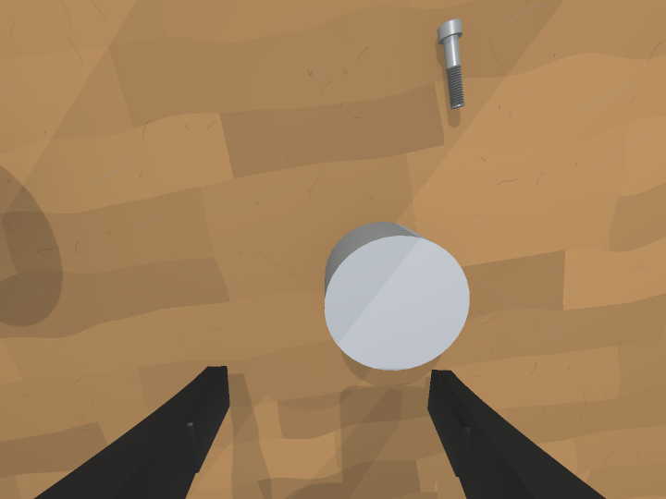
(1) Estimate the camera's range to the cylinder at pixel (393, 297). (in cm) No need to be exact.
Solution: ~7 cm.
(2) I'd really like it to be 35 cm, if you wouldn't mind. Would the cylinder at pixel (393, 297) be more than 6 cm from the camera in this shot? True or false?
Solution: True.
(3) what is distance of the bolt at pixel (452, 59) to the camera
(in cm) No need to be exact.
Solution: ~8 cm.
